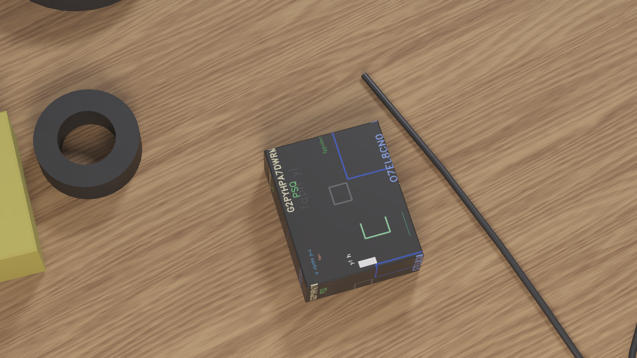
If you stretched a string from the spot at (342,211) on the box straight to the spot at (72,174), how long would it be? Approx. 5.8 in.
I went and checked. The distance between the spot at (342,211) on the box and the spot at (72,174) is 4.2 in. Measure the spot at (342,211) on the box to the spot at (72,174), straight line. 4.2 in.
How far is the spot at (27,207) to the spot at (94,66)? Approx. 3.1 in.
